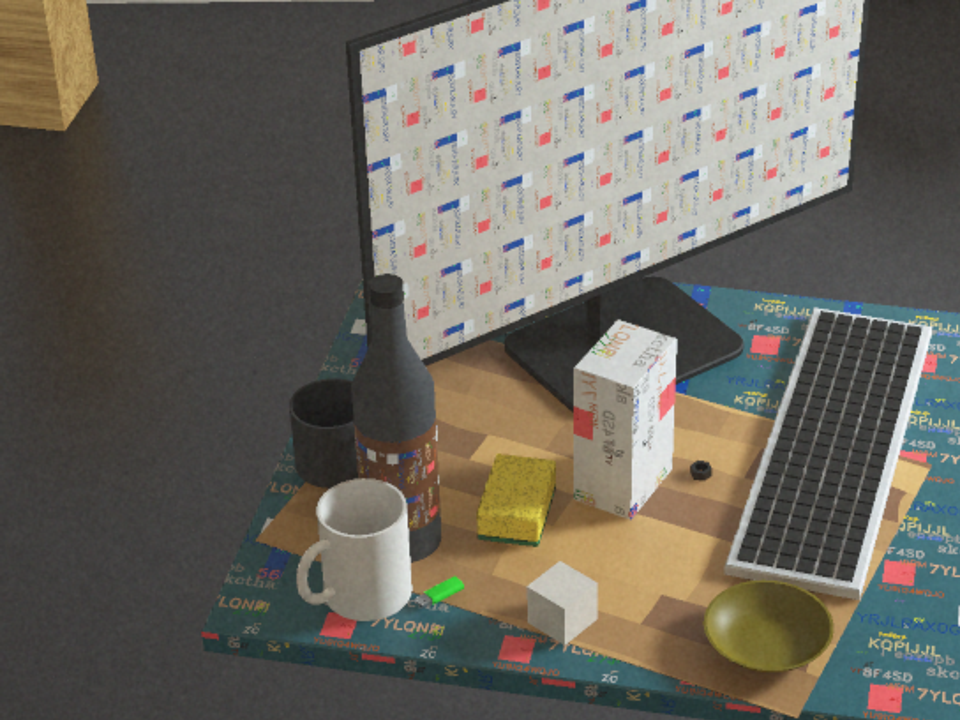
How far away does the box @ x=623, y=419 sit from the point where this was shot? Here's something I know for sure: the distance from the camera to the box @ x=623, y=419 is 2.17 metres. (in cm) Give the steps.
Depth ≈ 217.0 cm (your figure)
Answer: 217.0 cm
